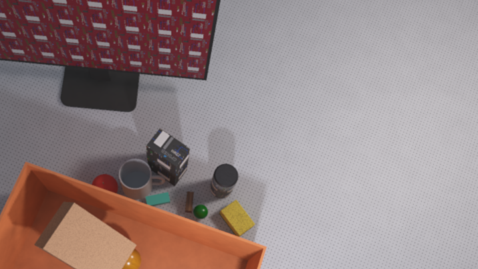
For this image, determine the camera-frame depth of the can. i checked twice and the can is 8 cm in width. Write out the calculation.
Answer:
Real size = 8.0 cm (your figure)
Edges: (212, 175), (234, 186)
Size in the image = √((234 - 212)² + (186 - 175)²) = 25 px
Focal length ≈ 480 px
Depth = focal length × real size / size in the image = 480 × 8.0 / 25 = 153.6 cm
